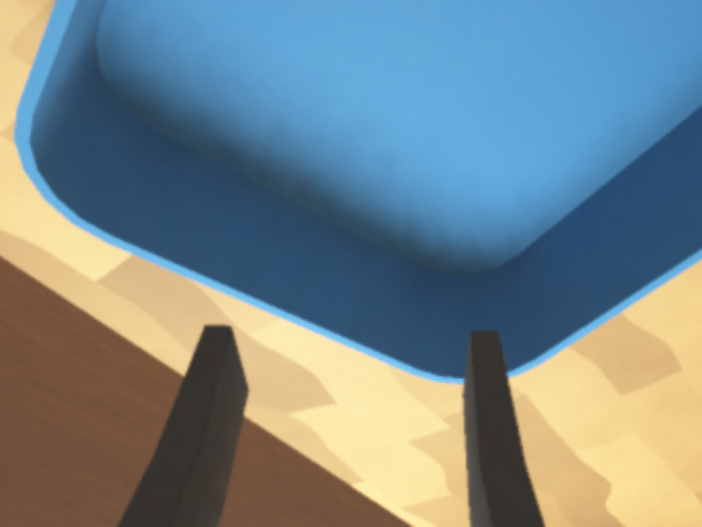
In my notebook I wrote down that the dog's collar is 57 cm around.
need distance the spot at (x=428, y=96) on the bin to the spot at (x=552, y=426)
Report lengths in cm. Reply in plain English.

The vector from the spot at (x=428, y=96) on the bin to the spot at (x=552, y=426) has a length of 24.5 cm.

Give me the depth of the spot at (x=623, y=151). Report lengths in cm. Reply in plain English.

The spot at (x=623, y=151) has a depth from the camera of 24.4 cm.

